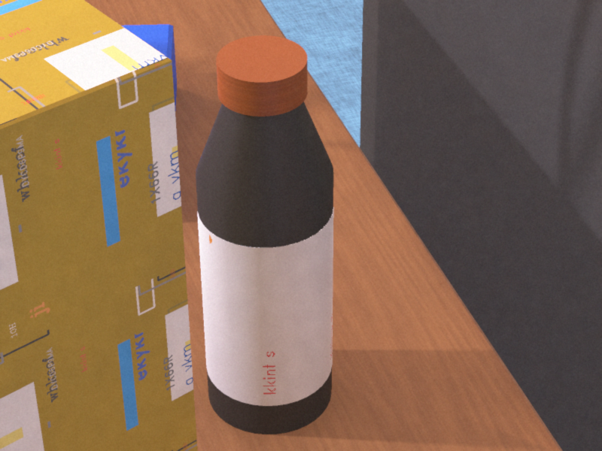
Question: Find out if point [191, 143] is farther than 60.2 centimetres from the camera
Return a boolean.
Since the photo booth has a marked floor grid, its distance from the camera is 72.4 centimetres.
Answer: true

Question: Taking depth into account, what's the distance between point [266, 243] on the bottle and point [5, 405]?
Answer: I get 13.5 centimetres.

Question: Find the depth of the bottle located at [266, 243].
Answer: 51.2 centimetres from the camera.

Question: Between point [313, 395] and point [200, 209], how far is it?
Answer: I get 9 centimetres.

